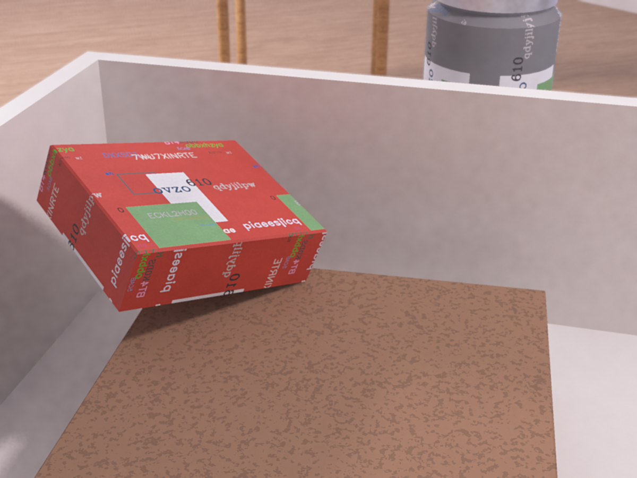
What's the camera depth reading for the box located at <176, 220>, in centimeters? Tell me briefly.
Somewhere near 35.6 cm.
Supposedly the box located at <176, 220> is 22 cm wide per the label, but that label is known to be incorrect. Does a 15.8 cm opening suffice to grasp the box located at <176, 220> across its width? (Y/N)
Y
